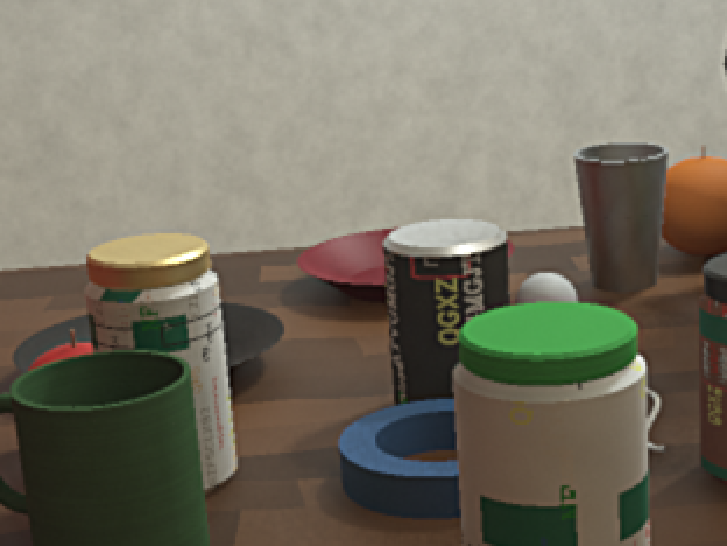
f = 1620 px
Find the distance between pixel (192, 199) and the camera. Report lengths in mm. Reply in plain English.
Its depth is about 3278 millimetres.
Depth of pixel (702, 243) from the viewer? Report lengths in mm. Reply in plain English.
About 1253 millimetres from the camera.
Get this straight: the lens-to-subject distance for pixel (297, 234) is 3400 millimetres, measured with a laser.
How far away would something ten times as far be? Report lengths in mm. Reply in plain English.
That would be 34000 millimetres.
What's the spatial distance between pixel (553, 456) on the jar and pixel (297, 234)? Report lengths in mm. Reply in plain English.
Straight line: 2708 millimetres.
